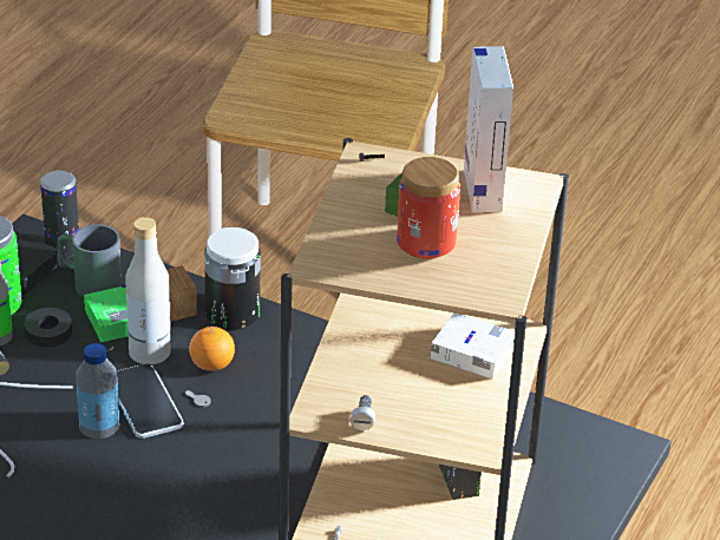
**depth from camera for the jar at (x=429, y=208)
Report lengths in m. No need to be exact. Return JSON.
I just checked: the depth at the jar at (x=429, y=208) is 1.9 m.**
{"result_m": 1.9}

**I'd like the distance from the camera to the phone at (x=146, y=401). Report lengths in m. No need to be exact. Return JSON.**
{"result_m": 2.3}

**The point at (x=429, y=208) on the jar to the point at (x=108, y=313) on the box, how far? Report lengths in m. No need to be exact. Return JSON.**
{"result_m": 0.6}

